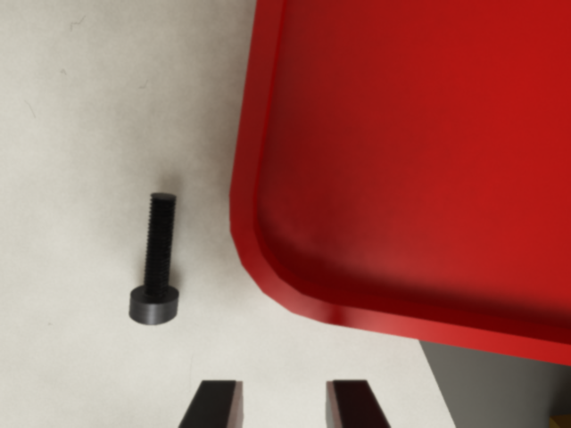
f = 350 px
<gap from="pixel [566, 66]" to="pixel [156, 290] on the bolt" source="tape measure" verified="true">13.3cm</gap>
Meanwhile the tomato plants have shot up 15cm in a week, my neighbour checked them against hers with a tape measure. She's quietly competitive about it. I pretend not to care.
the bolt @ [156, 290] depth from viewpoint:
10.5cm
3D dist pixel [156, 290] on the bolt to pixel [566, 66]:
13.3cm
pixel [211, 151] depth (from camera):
10.6cm
